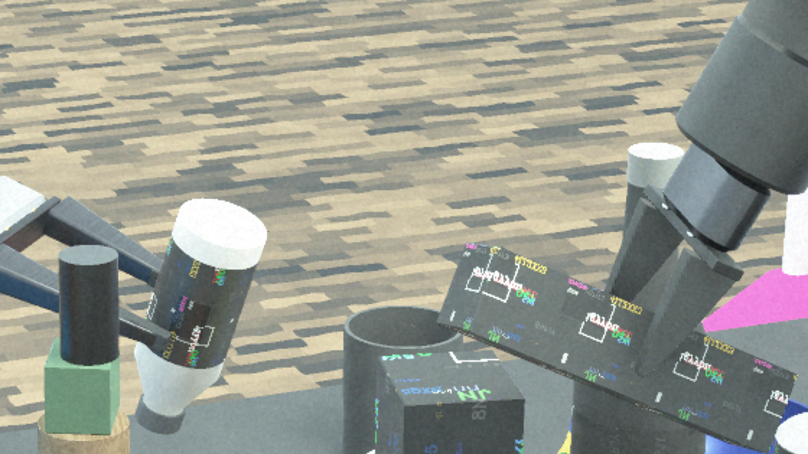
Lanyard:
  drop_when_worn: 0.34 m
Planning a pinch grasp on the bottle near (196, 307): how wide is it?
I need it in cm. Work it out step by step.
Depth ~ 170.7 cm
Edge pixels: (148, 303), (235, 332)
Apparent size = sqrt((235 - 148)**2 + (332 - 303)**2) = 92 px
Focal length ~ 2810 px
Real size = depth * apparent size / focal length = 170.7 * 92 / 2810 = 5.6 cm
